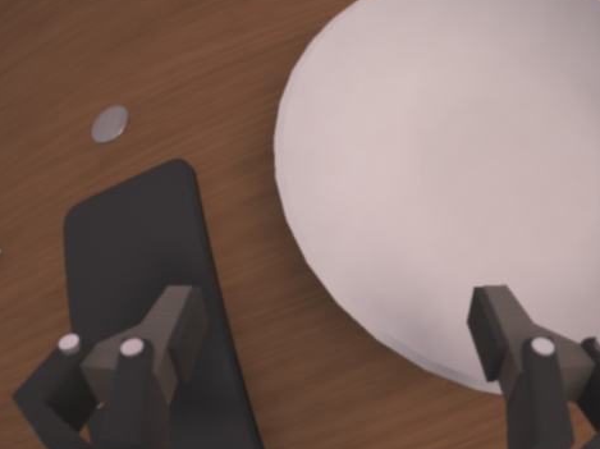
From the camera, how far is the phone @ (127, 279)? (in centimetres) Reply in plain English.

The camera depth at the phone @ (127, 279) is 18.7 cm.

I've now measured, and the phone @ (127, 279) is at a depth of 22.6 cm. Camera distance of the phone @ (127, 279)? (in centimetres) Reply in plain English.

The distance between the lens and the phone @ (127, 279) is 22.6 cm.

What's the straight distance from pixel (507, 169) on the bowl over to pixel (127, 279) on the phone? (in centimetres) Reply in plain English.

The direct distance between pixel (507, 169) on the bowl and pixel (127, 279) on the phone works out to 20.5 cm.

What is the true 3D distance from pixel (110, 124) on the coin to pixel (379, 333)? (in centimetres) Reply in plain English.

The 3D distance between pixel (110, 124) on the coin and pixel (379, 333) comes to 23.2 cm.

